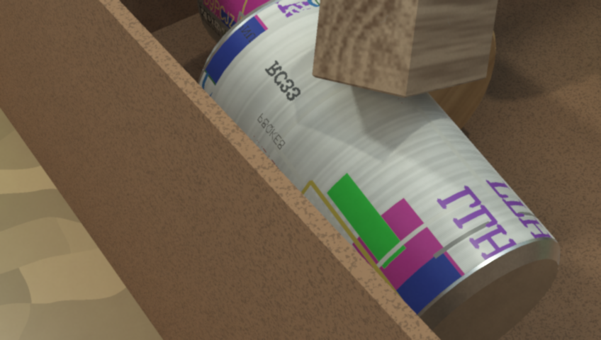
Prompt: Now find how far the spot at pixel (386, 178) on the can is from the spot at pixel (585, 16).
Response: 24.7 centimeters

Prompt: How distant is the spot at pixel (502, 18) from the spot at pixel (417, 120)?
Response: 21.5 centimeters

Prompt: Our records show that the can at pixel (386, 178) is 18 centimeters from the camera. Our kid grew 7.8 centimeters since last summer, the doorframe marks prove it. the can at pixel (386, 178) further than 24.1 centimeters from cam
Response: no

